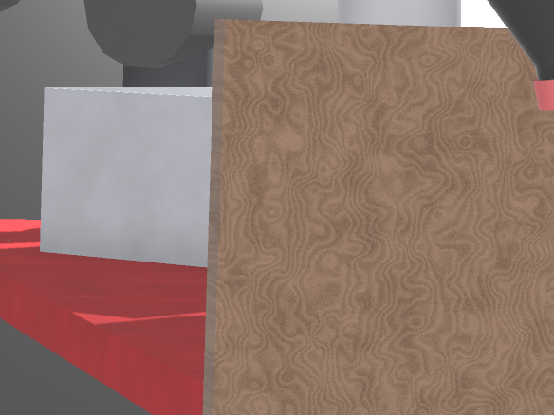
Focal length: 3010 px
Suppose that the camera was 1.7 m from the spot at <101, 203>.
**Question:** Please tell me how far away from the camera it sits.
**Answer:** 1.7 m

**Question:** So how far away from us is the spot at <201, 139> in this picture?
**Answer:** about 1.66 m

